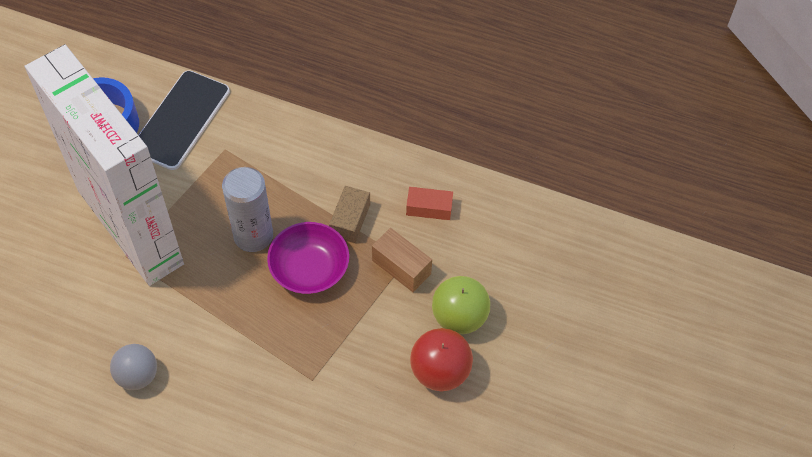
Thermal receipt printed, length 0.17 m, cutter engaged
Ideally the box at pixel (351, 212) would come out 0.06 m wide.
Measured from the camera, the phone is 1.65 m away.
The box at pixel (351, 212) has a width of 0.04 m.
